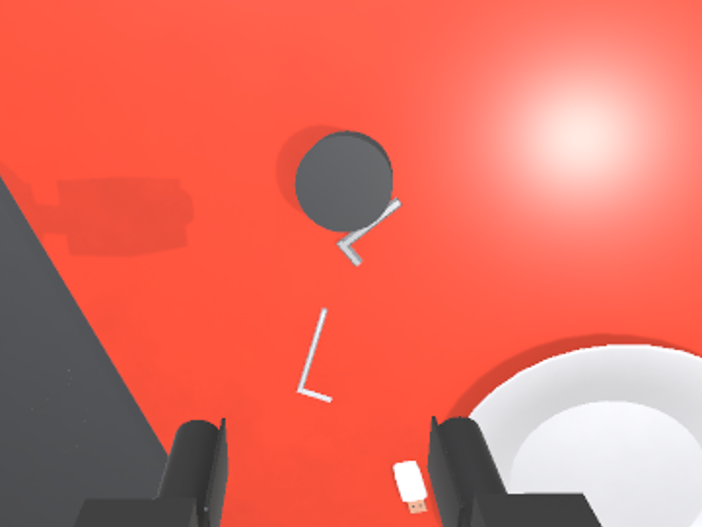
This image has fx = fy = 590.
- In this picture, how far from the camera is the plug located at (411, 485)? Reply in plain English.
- The plug located at (411, 485) sits 0.436 m from the camera.
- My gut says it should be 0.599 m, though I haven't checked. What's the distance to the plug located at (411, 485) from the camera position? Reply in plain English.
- The plug located at (411, 485) is at a depth of 0.436 m.
